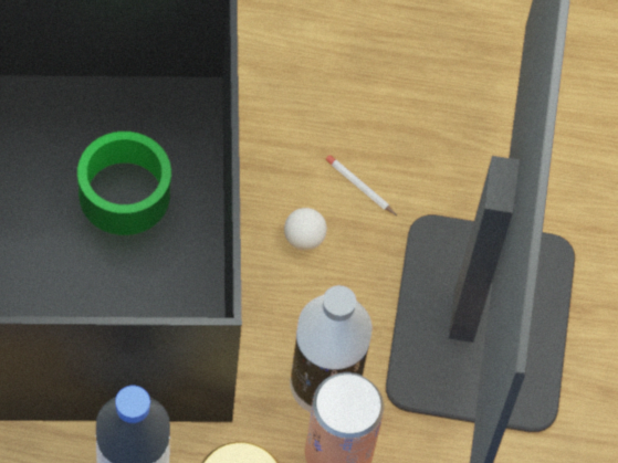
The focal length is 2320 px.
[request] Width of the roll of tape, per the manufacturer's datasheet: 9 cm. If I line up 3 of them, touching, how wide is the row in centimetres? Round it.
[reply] Going by the figure you gave, it's 27 cm.
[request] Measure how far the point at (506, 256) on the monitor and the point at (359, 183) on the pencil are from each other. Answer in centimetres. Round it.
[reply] 34 cm
